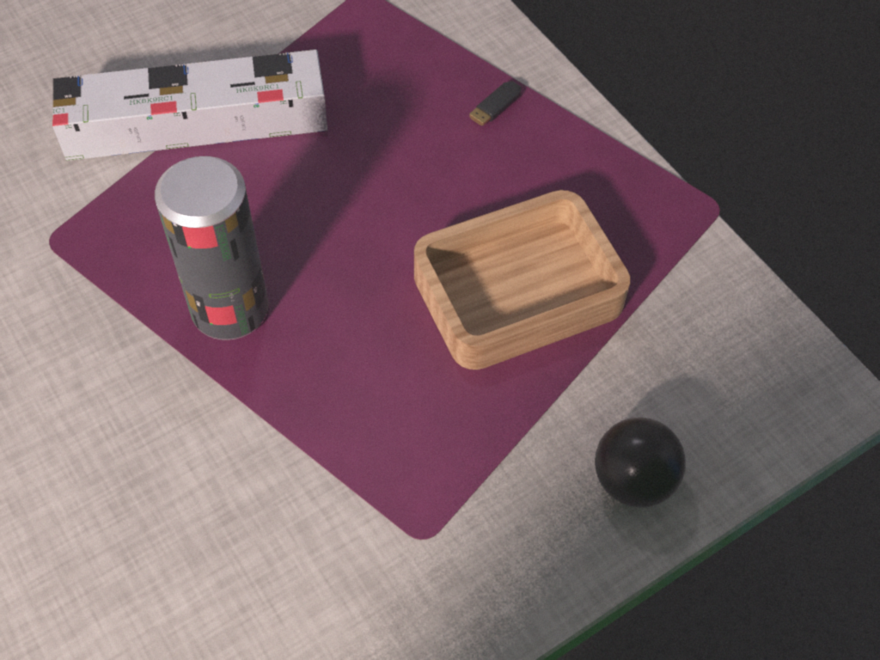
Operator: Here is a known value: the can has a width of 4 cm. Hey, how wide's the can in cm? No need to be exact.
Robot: 4 cm.
